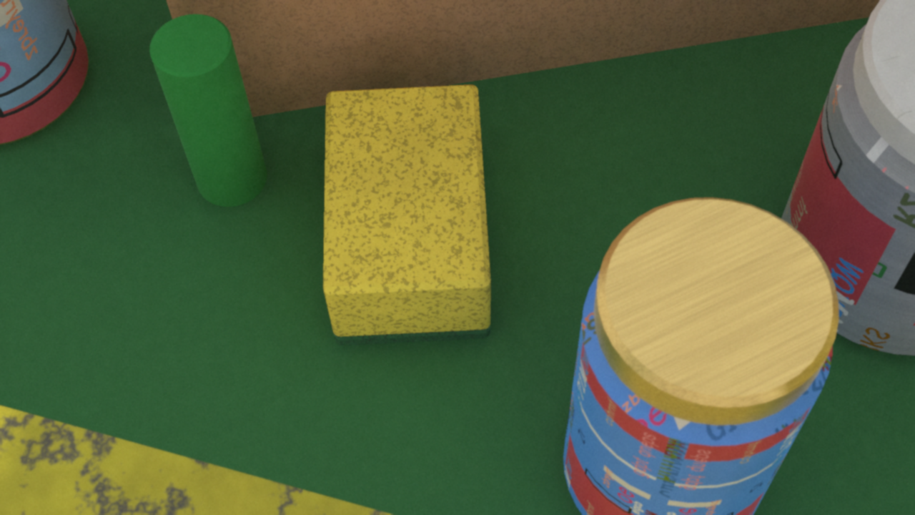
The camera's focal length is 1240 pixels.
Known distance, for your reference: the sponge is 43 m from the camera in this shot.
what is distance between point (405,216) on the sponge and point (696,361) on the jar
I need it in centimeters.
about 14.9 centimetres
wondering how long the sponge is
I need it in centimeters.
about 9.3 centimetres
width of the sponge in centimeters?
about 5.6 centimetres
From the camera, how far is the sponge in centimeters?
Roughly 42.6 centimetres. The 43 m figure must have the wrong number or unit.
